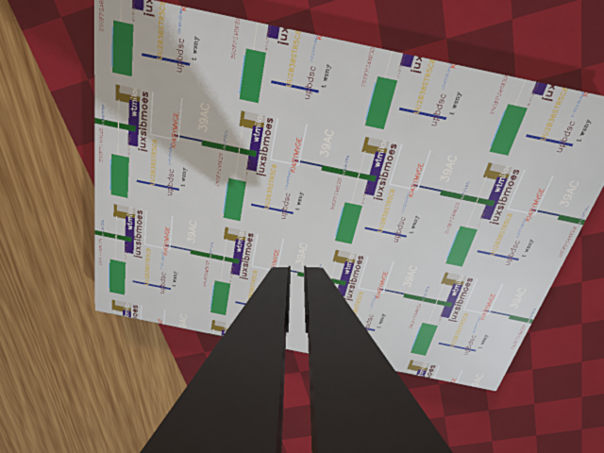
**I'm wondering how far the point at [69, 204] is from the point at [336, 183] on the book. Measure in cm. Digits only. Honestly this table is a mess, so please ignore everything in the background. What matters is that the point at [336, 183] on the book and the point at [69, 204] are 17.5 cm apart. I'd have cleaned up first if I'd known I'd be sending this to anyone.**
17.5

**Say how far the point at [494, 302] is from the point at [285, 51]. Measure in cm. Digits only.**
18.8

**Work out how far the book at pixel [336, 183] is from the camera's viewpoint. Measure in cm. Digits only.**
20.1

